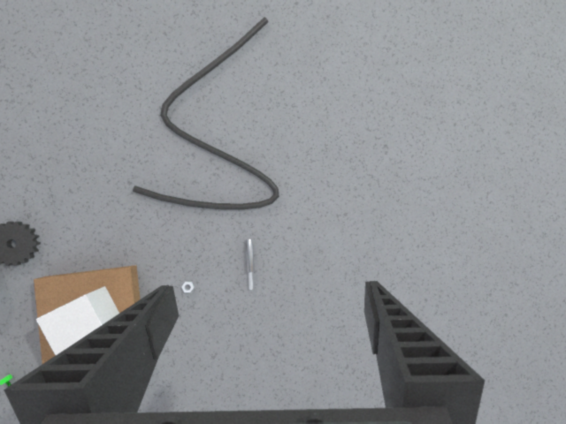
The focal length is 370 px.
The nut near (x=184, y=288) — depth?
0.373 m
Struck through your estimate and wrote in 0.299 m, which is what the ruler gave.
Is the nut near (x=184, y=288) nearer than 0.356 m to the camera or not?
Yes
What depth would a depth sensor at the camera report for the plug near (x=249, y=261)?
0.301 m
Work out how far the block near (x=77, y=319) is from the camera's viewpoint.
0.25 m
